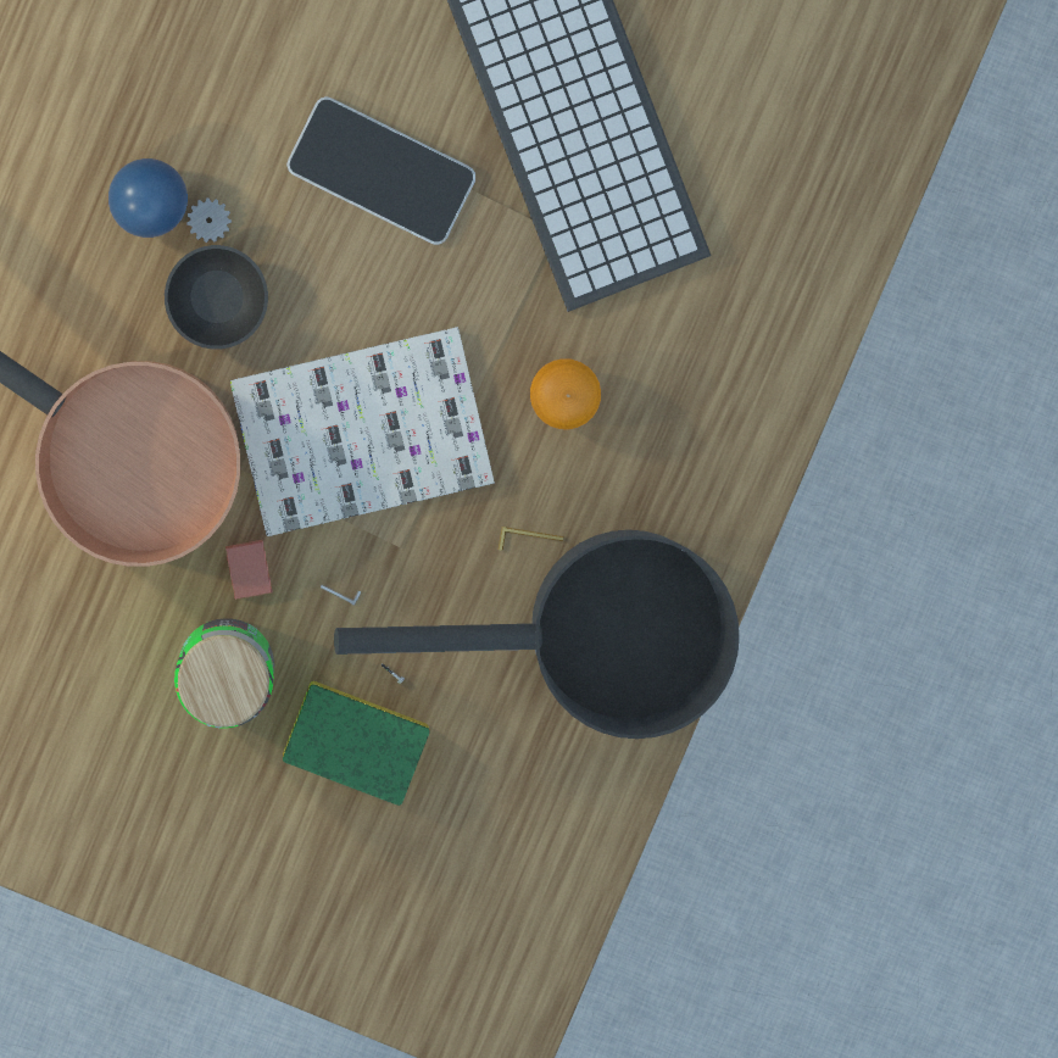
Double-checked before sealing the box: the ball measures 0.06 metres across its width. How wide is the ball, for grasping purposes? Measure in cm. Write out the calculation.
Actual span ≈ 6.0 cm (given)
So the width is 6.0 cm.
